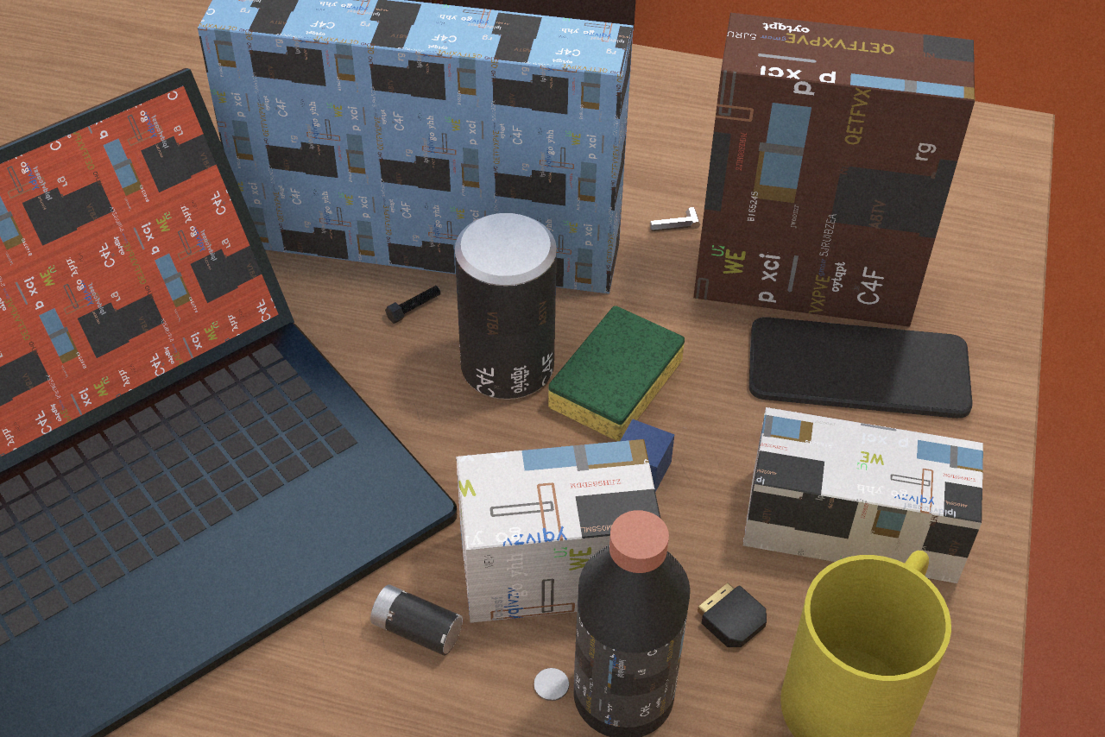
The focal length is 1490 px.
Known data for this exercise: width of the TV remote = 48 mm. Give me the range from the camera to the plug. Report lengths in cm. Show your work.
True span ≈ 3.6 cm
Edges: (711, 595), (755, 635)
Apparent span = √((755 − 711)² + (635 − 595)²) = 59 px
Depth = focal length × true span / apparent span = 1490 × 3.6 / 59 = 90.9 cm
